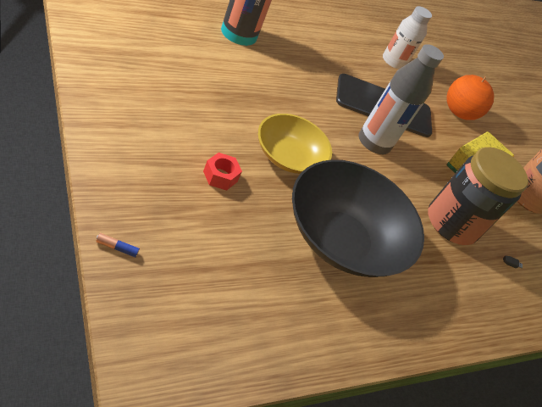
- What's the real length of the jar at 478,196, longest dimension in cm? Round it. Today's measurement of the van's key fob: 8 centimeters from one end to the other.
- Roughly 13 centimeters
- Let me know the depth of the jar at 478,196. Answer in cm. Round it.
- Roughly 73 centimeters
